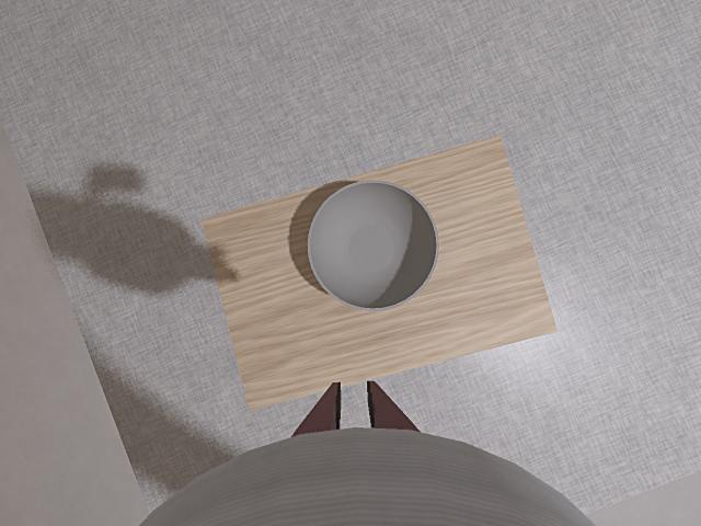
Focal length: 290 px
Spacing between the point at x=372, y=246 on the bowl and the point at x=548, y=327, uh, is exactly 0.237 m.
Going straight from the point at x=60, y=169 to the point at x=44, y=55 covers 0.159 m.
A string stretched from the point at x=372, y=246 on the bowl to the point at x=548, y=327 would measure 0.237 m.
